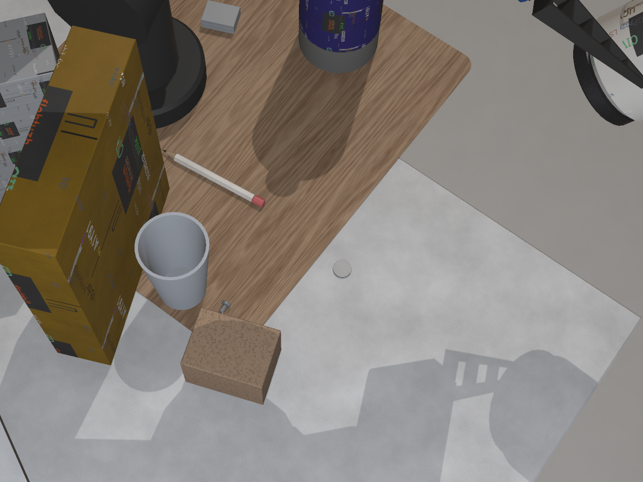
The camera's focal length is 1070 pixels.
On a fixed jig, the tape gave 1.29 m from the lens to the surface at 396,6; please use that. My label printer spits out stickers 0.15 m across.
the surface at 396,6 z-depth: 1.29 m.
